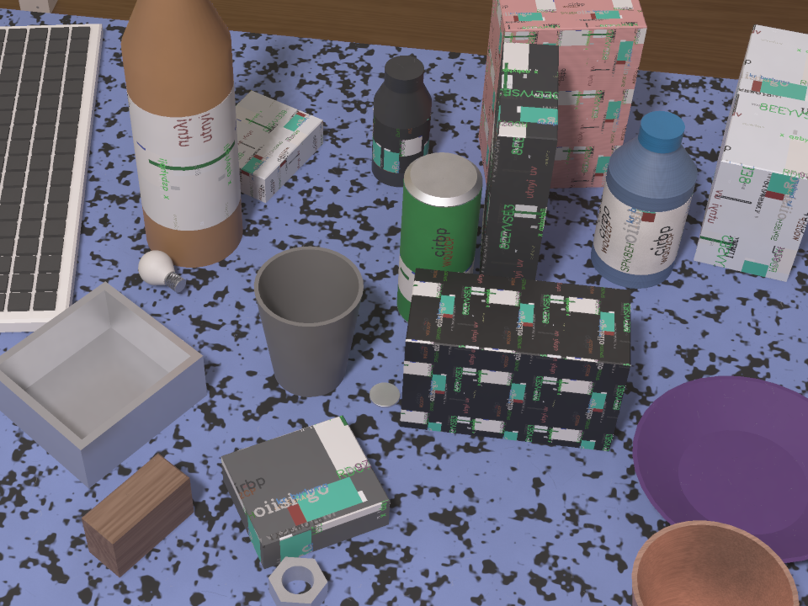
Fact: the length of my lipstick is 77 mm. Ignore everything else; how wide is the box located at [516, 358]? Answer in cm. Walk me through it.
Depth ≈ 90.5 cm
Endpoints: (405, 348), (629, 371)
Size in the image = √((629 − 405)² + (371 − 348)²) = 225 px
Focal length ≈ 1420 px
True size = depth × size in the image / focal length = 90.5 × 225 / 1420 = 14.3 cm
